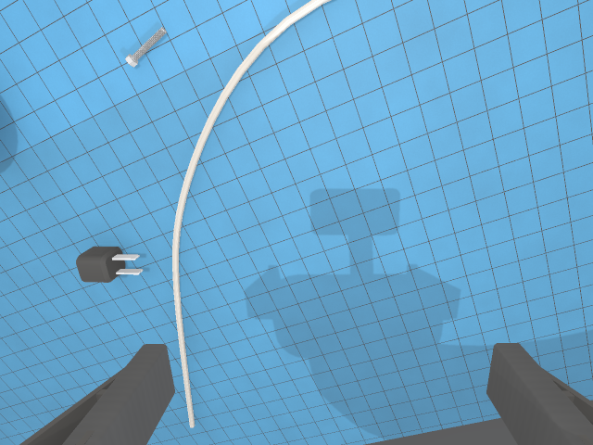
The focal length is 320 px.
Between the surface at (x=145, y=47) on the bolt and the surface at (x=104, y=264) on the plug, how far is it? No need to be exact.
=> 15 cm.
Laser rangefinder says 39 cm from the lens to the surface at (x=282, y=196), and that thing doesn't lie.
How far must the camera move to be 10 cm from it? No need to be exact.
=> 29 cm.
